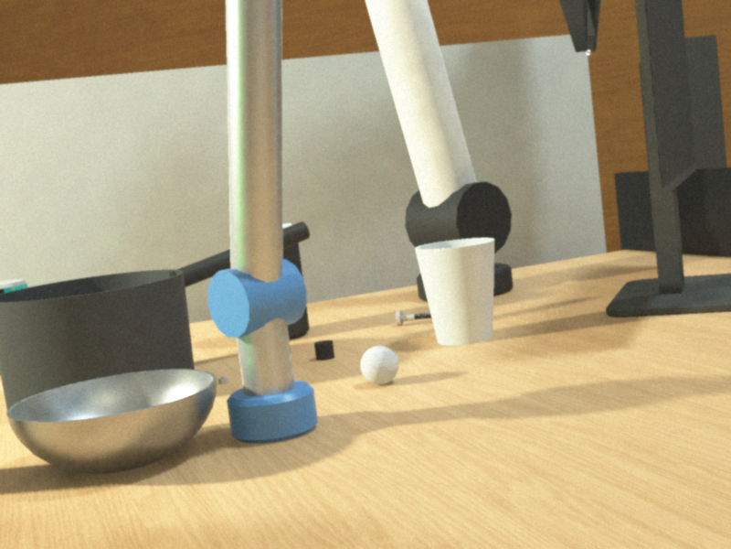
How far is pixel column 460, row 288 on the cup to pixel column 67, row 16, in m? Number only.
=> 3.919
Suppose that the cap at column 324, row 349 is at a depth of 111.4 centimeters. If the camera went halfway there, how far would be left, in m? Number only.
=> 0.557
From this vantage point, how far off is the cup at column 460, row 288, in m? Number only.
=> 1.092
